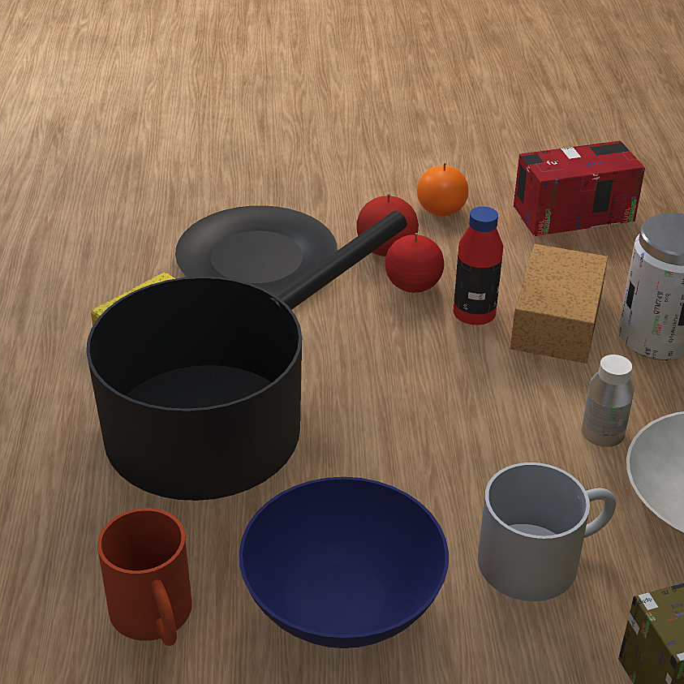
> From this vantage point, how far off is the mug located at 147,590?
About 96.5 centimeters
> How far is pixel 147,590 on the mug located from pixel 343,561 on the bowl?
About 18.6 centimeters
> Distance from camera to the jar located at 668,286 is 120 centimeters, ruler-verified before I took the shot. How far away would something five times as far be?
600 centimeters
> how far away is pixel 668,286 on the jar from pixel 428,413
About 27.2 centimeters
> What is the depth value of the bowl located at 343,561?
About 104.3 centimeters
